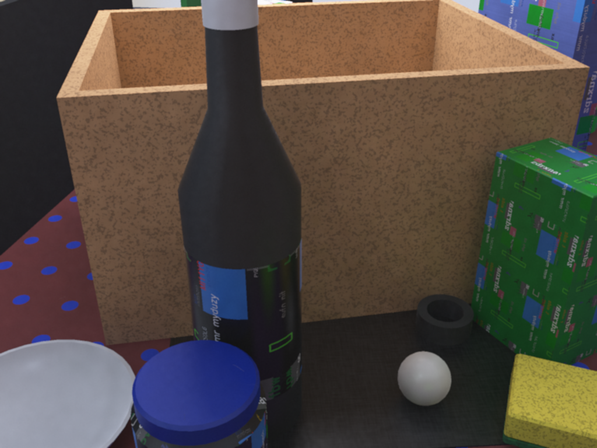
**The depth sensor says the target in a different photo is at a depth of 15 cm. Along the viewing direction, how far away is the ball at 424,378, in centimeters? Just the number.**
45.8

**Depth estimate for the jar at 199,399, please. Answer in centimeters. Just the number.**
34.9

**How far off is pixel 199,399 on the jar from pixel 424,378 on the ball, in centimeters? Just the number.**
18.3

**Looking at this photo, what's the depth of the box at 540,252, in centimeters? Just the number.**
47.7

